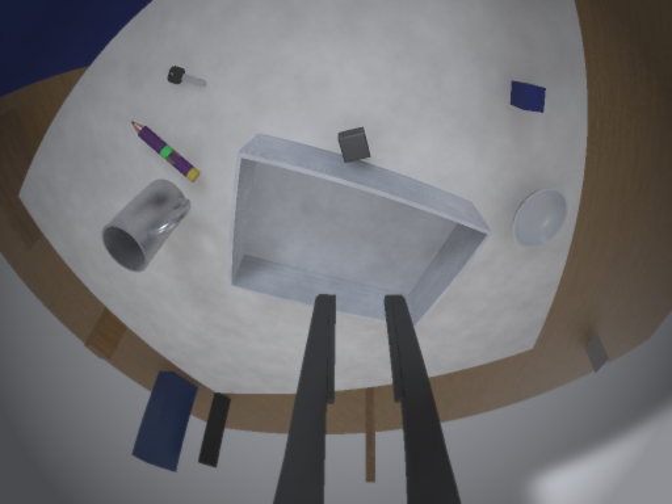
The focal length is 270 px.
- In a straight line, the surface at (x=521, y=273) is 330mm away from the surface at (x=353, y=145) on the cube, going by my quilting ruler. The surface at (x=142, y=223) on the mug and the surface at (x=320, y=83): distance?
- I get 221mm.
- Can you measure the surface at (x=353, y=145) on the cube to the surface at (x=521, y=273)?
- It's 330mm.
